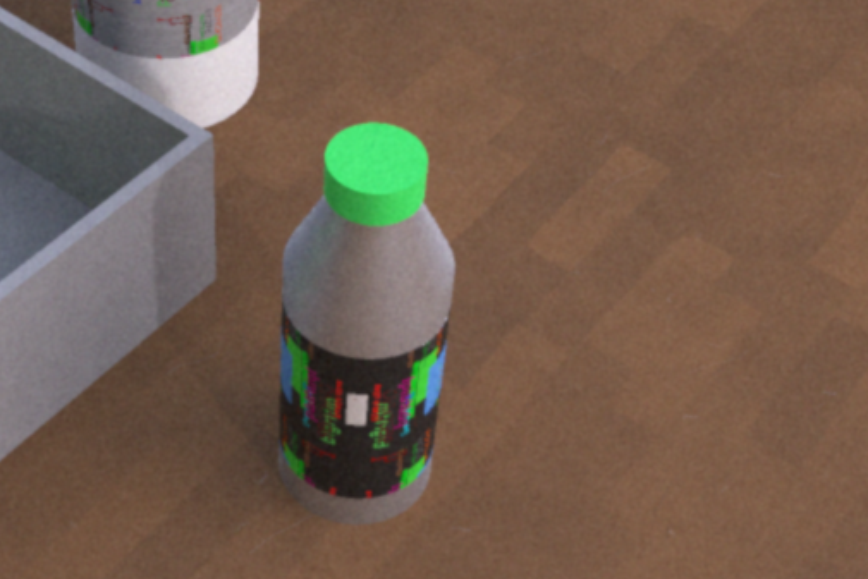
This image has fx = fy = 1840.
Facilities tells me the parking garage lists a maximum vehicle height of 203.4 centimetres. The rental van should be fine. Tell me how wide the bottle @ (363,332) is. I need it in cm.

5.1 centimetres

